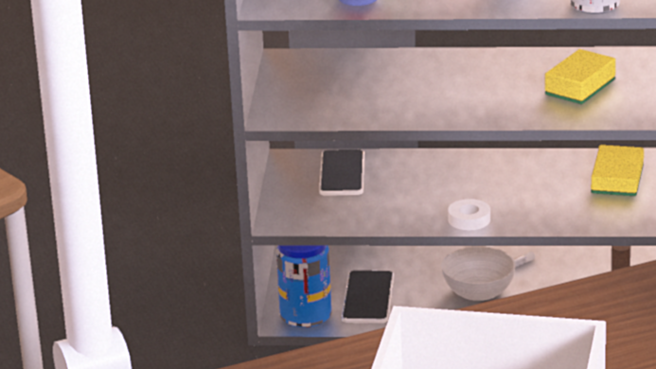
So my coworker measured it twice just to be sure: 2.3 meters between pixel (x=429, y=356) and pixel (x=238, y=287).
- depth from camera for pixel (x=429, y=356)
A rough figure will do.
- about 2.9 meters
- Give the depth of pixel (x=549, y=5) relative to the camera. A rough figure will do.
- about 4.6 meters
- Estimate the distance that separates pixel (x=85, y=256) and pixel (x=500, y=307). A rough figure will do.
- about 0.8 meters
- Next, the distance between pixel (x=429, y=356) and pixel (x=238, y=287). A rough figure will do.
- 2.3 meters
